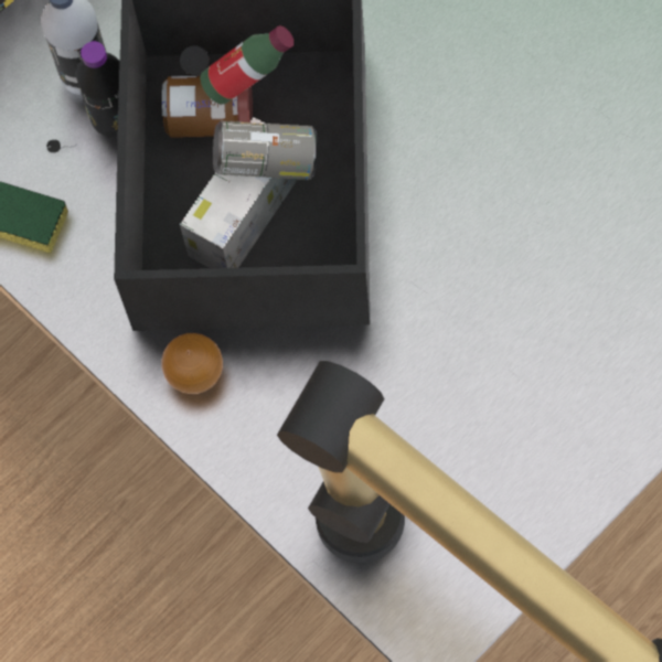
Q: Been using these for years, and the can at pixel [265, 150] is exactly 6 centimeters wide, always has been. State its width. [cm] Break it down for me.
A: Physical size = 6.0 cm, as given
Answer: 6.0 cm
